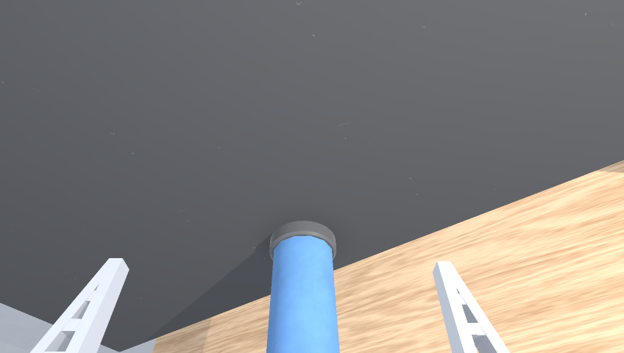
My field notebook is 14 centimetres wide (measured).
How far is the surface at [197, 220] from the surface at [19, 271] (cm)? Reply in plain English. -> From the surface at [197, 220] to the surface at [19, 271] it is 30.1 centimetres.
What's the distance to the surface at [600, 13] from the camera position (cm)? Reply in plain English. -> The camera is separated from the surface at [600, 13] by 31.4 centimetres.
